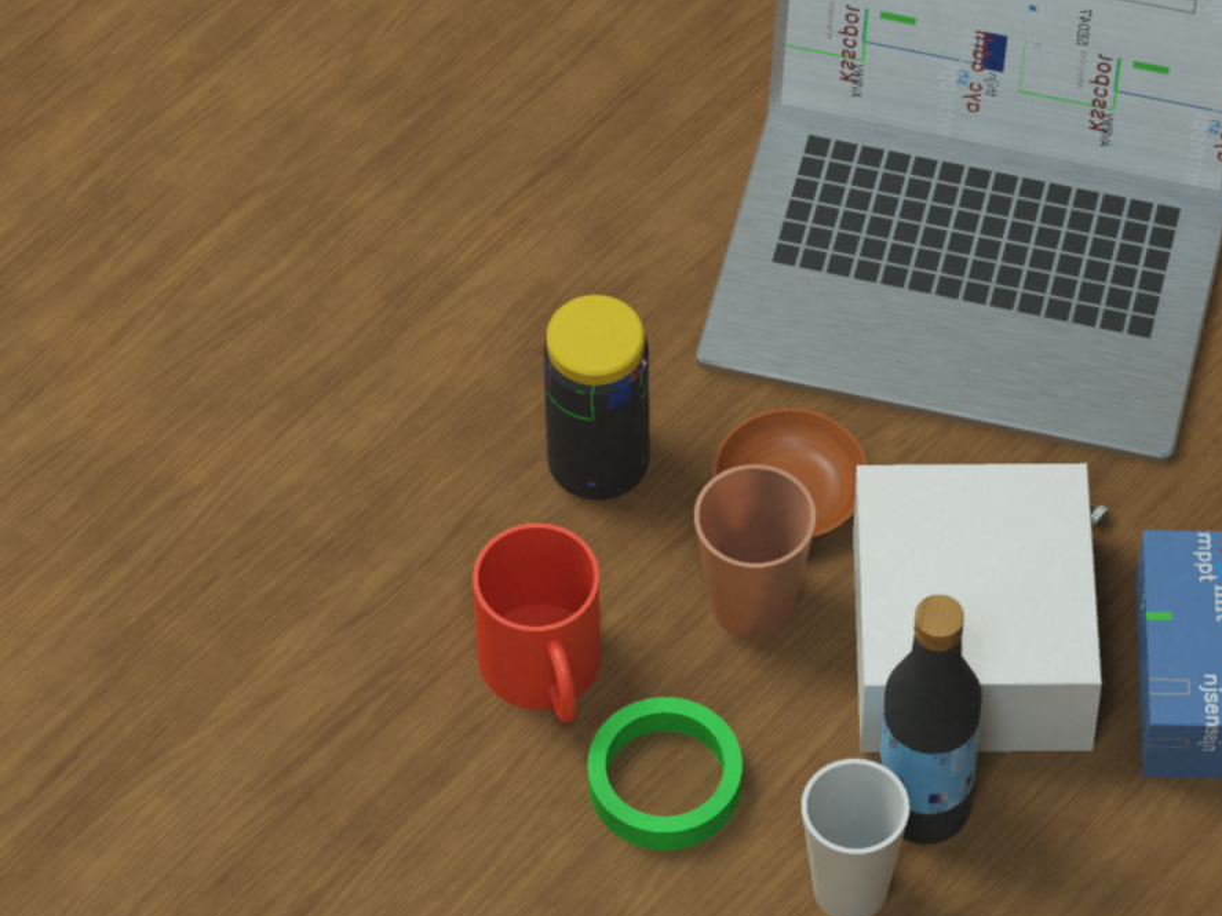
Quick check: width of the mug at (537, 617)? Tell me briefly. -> My estimate is 0.08 metres.
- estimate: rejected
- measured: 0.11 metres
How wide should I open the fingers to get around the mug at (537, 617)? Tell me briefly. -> That's given as 0.11 metres.
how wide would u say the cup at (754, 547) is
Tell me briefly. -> 0.1 metres wide.
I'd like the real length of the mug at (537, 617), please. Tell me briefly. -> 0.17 metres.
